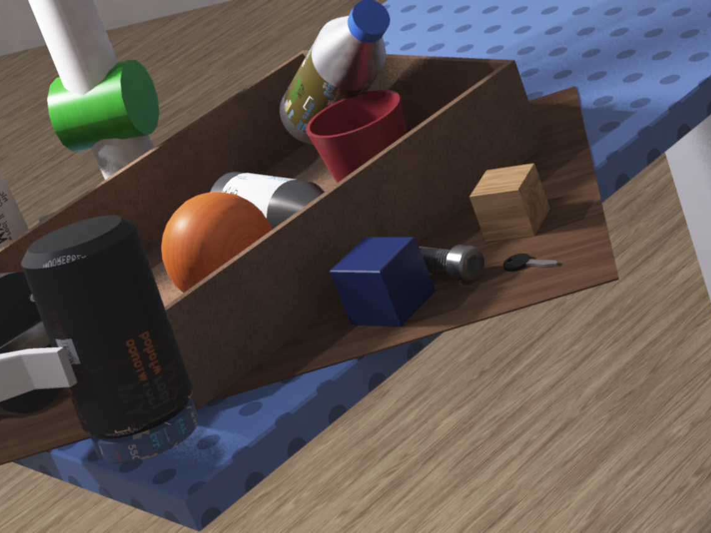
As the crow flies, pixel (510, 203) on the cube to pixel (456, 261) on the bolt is 0.065 m.
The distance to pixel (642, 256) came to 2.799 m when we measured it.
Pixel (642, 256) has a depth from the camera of 2.799 m.
